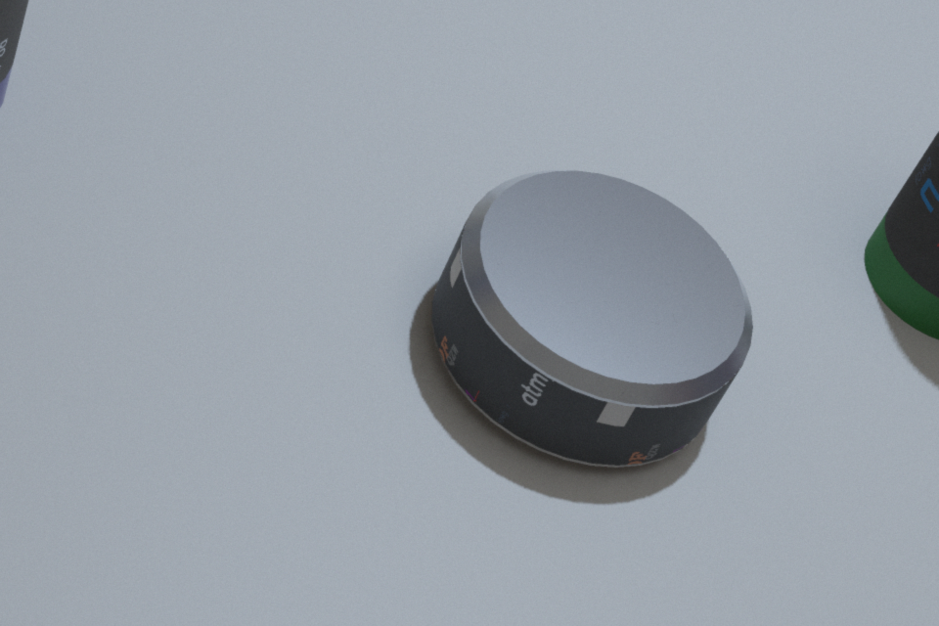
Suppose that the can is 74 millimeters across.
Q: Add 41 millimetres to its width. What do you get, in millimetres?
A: 115 millimetres
